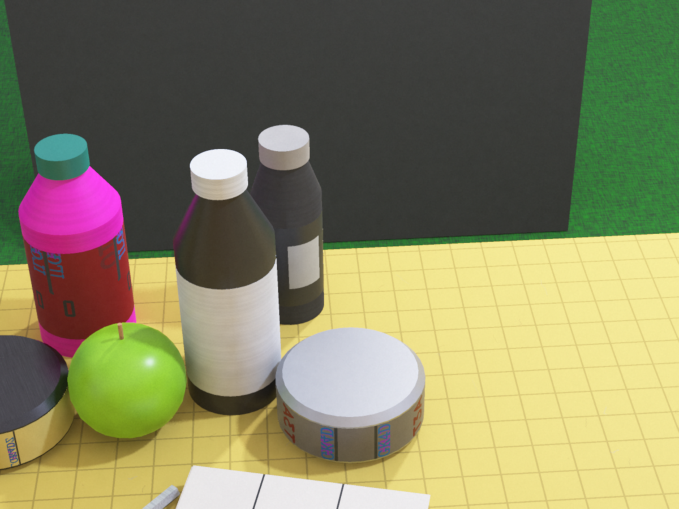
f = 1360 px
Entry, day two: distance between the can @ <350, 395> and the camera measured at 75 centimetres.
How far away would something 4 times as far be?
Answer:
300 centimetres.
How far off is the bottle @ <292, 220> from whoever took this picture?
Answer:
Approximately 81 centimetres.
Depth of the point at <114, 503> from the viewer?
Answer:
Approximately 73.4 centimetres.
